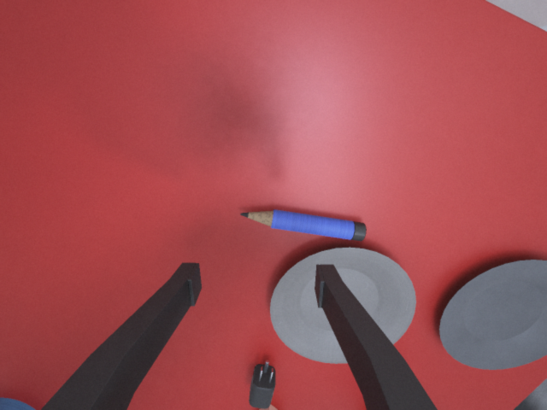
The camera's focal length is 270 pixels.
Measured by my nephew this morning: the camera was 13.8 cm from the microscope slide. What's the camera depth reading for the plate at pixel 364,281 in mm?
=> 296 millimeters or so.
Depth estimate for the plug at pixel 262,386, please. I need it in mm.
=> Estimated at 320 millimeters.
